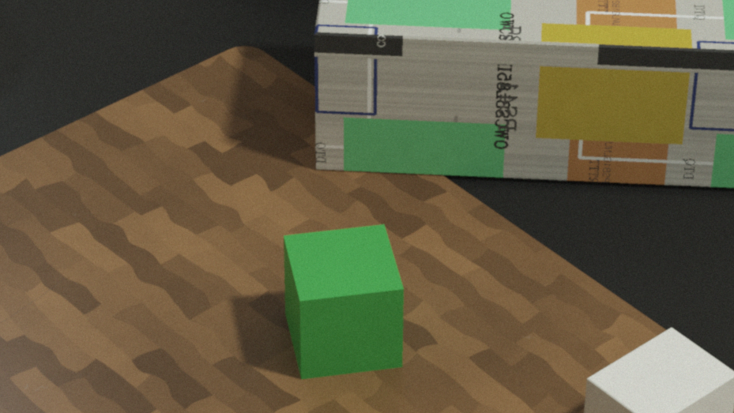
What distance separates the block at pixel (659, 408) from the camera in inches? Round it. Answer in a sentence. The camera is separated from the block at pixel (659, 408) by 32 inches.
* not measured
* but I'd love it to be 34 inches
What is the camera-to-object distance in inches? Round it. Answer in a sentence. The camera is separated from the block at pixel (659, 408) by 32 inches.
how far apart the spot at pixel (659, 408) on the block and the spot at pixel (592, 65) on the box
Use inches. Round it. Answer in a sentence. The distance from the spot at pixel (659, 408) on the block to the spot at pixel (592, 65) on the box is 7 inches.
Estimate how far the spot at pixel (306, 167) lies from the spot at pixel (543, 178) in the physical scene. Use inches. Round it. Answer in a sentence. A string stretched from the spot at pixel (543, 178) to the spot at pixel (306, 167) would measure 4 inches.
